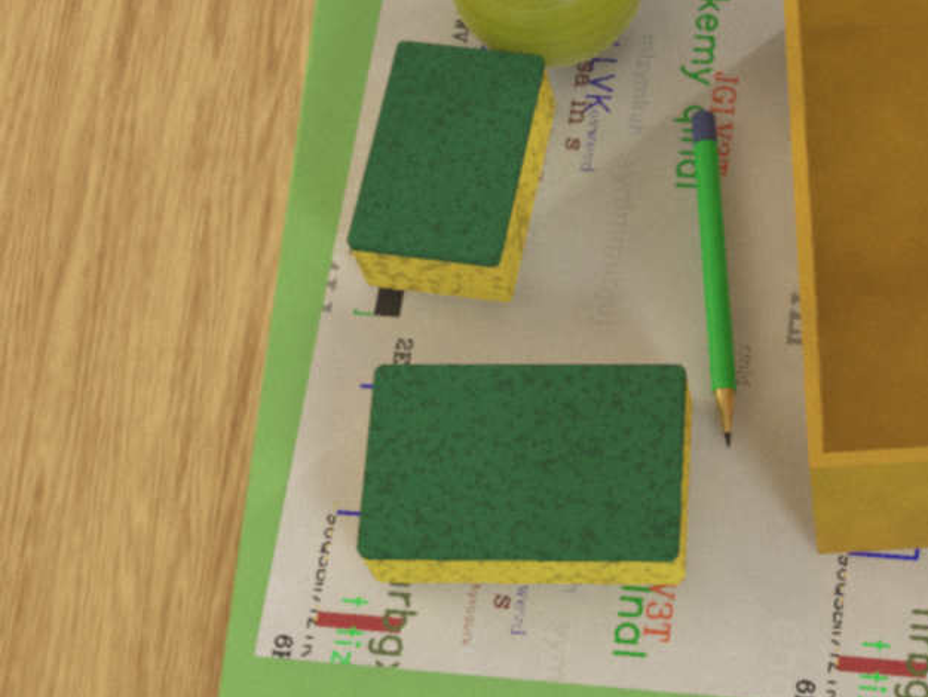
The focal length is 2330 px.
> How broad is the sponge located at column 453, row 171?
2.6 in
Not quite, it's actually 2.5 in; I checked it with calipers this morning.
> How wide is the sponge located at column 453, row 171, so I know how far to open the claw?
2.5 in
